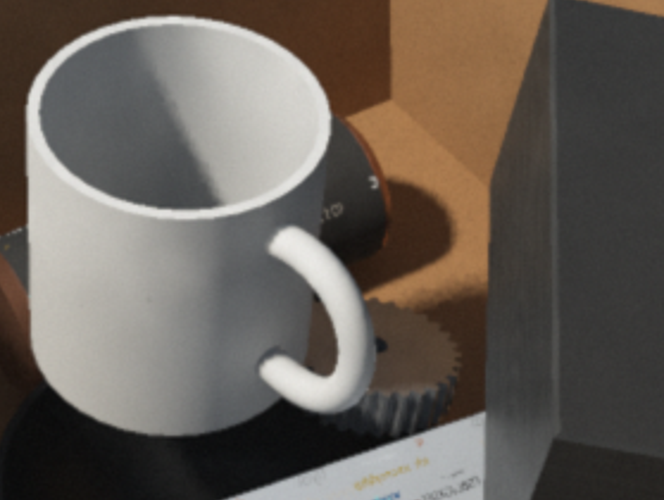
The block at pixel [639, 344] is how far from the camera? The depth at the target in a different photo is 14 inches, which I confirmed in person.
22 inches
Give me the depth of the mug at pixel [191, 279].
25.1 inches
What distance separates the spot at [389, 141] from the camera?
34.6 inches
